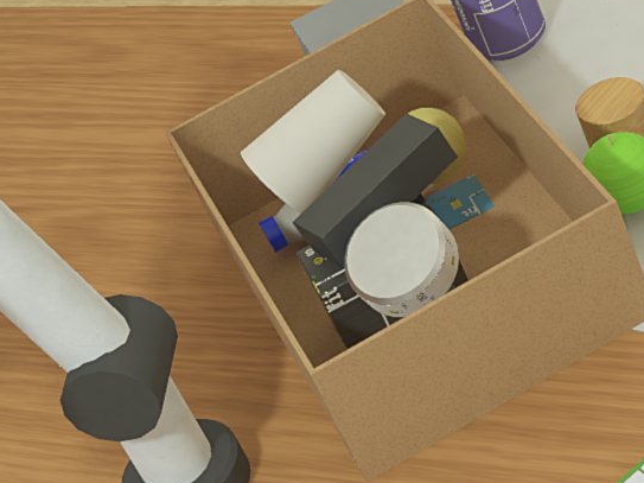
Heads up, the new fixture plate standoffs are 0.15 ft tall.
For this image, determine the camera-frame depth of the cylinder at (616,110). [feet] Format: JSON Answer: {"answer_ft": 5.9}
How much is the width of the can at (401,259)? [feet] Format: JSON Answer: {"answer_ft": 0.3}
